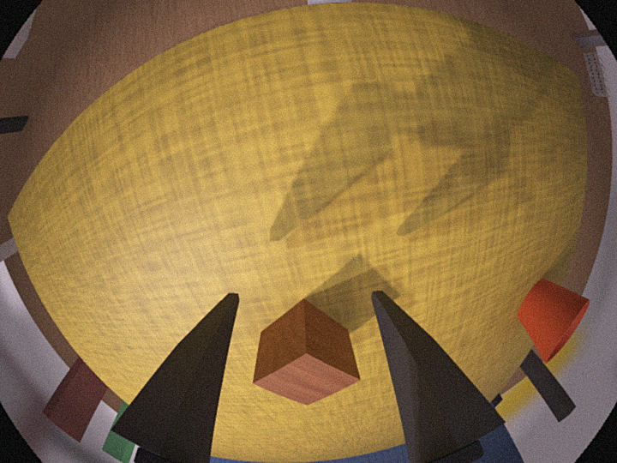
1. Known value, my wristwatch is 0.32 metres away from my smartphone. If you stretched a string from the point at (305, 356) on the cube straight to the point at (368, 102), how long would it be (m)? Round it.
roughly 0.13 metres
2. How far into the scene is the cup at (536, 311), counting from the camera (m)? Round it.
Around 0.14 metres.
